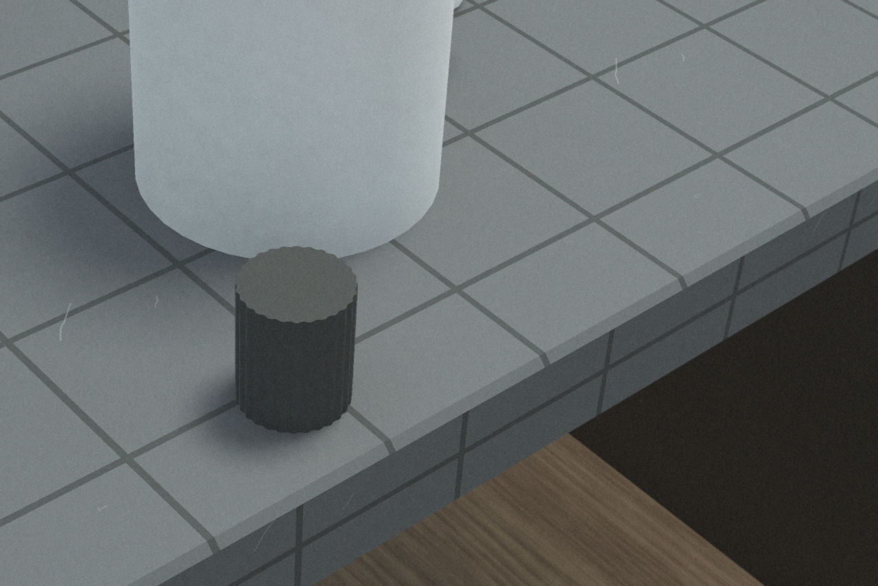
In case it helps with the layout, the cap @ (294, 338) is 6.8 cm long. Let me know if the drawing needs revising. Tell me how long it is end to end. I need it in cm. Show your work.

Real span = 6.8 cm (your figure)
Answer: 6.8 cm
